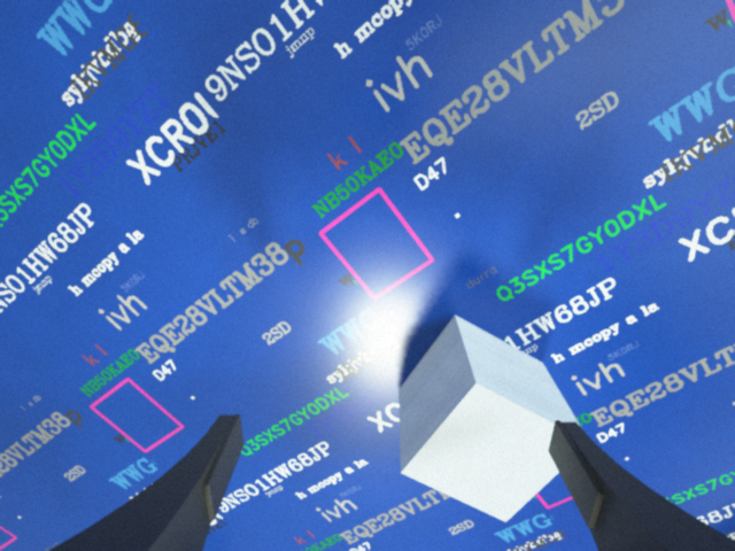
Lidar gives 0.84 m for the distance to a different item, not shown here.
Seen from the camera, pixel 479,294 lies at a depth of 0.191 m.
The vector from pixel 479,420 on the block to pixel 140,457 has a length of 0.207 m.
